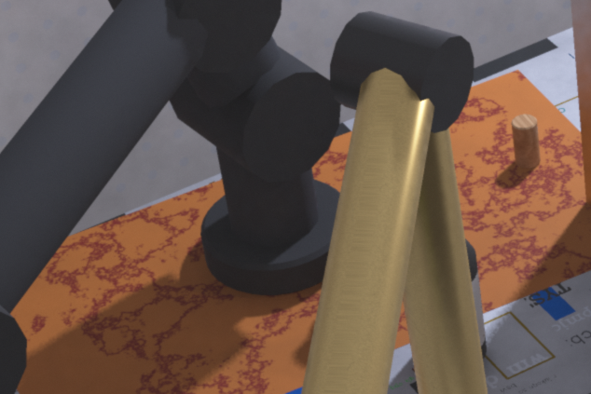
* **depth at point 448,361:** 1.57 metres
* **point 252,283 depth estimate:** 2.11 metres
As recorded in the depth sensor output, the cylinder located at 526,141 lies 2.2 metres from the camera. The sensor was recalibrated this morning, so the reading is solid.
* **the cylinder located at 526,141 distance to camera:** 2.2 metres
